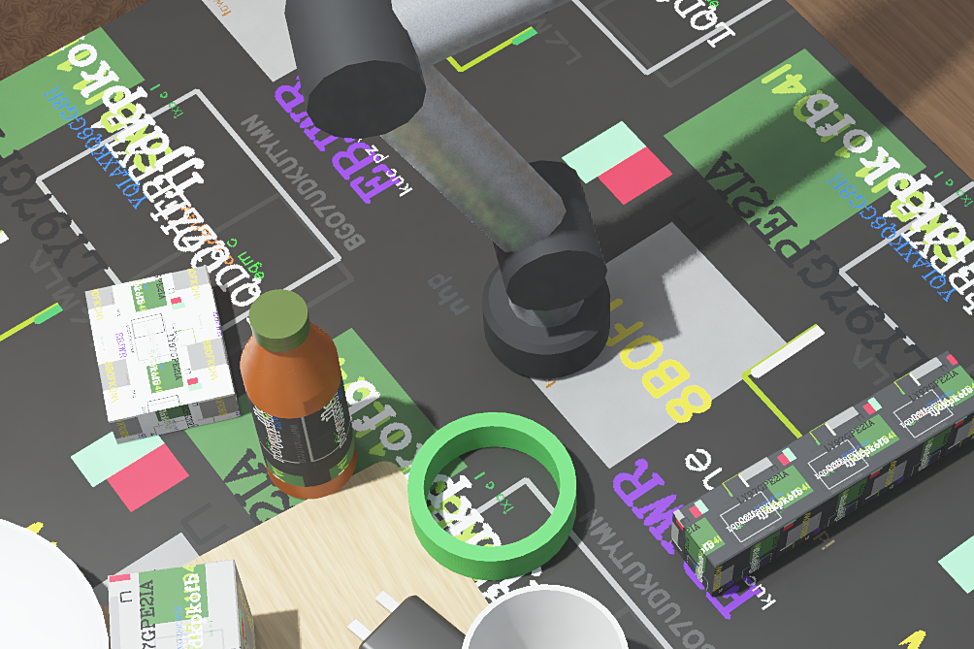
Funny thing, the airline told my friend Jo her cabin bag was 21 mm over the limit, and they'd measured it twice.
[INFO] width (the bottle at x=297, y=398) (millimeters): 50
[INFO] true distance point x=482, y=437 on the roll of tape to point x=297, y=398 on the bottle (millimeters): 137
